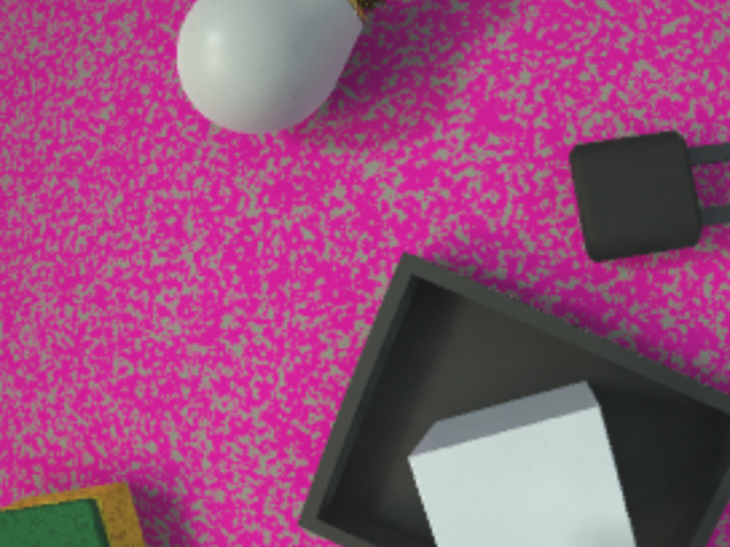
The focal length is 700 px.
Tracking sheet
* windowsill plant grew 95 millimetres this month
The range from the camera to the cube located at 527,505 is 184 millimetres.
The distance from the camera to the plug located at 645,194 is 212 millimetres.
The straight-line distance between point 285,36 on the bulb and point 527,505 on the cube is 160 millimetres.
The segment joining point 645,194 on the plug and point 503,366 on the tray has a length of 78 millimetres.
